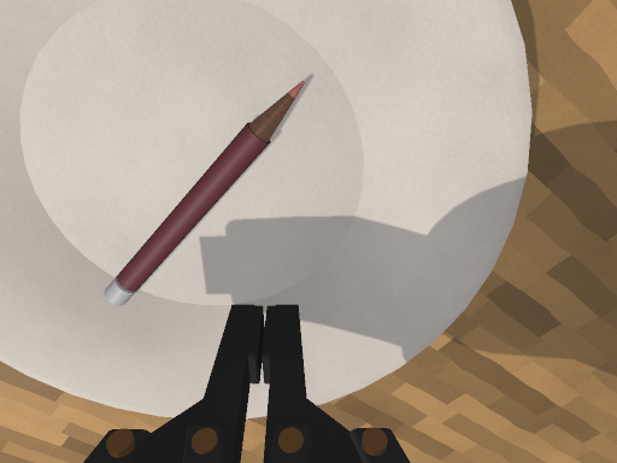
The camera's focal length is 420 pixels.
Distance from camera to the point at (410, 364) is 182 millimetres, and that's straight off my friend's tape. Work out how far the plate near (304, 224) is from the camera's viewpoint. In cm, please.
14 centimetres
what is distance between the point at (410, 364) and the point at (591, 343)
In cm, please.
7.5 centimetres
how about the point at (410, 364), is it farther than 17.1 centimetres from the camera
yes
